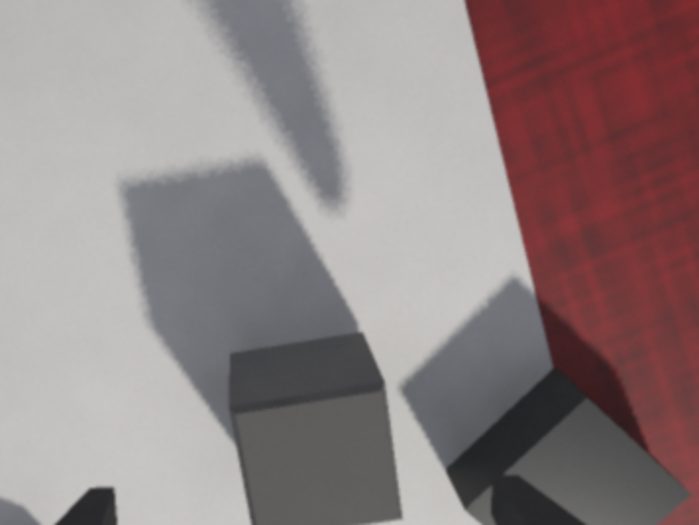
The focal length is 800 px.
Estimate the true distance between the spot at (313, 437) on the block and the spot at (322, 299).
36 millimeters
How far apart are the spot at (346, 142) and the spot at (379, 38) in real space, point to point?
22 millimeters
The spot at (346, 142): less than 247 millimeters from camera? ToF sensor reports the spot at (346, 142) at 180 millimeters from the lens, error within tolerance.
Yes
